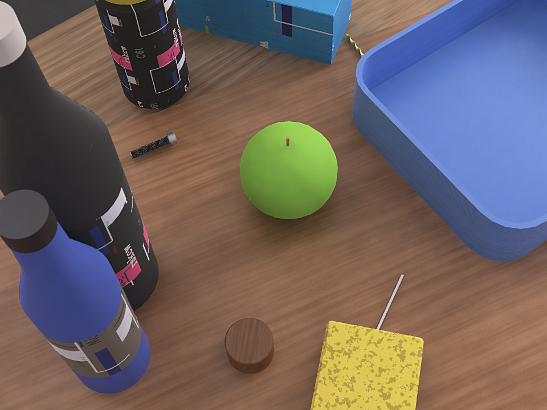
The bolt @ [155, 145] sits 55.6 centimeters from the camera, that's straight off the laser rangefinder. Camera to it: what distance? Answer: 55.6 centimeters
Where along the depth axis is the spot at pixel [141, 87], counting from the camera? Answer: 55.4 centimeters
